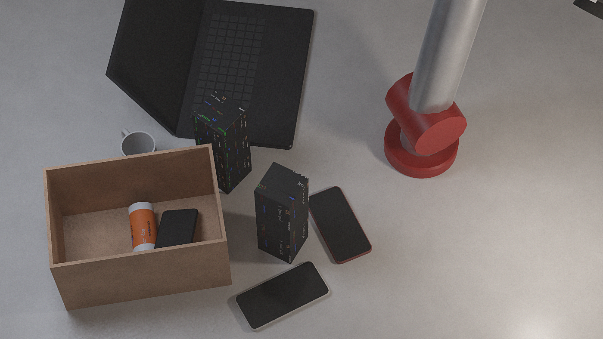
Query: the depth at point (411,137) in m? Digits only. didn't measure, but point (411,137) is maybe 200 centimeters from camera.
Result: 2.21
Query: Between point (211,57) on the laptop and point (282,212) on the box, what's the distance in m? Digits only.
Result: 0.51
